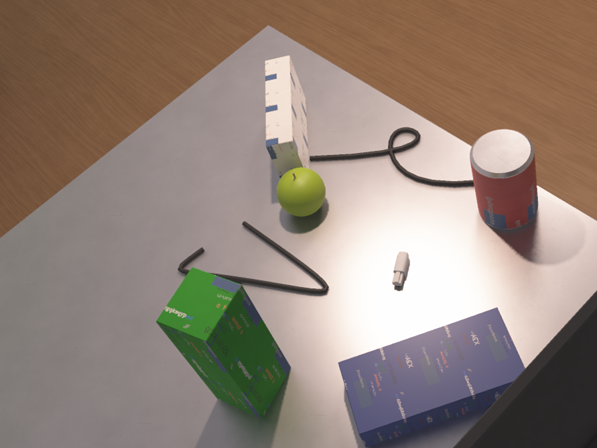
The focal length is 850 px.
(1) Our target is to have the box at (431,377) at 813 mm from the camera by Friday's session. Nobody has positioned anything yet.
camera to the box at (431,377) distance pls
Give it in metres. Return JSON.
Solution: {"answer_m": 0.922}
